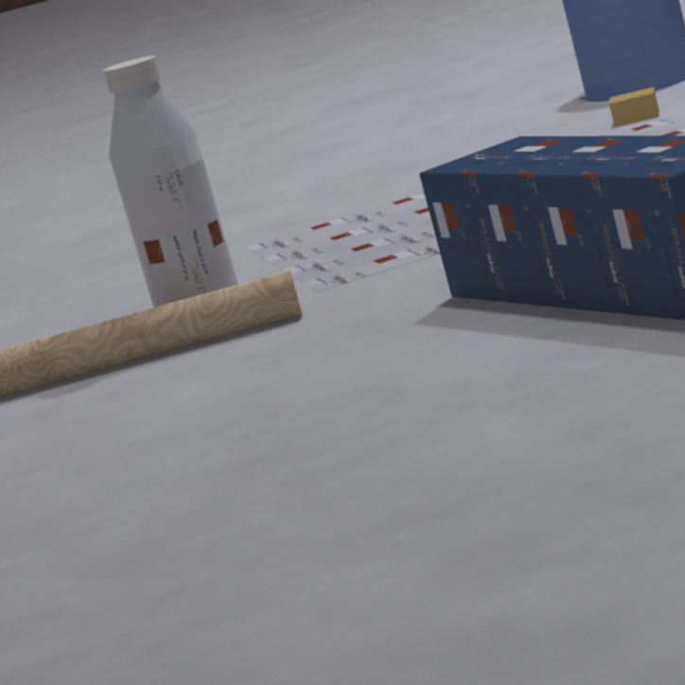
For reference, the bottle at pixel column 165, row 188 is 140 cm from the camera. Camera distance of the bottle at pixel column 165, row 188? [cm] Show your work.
Distance from the camera ~ 140.0 cm (as stated)
Answer: 140.0 cm
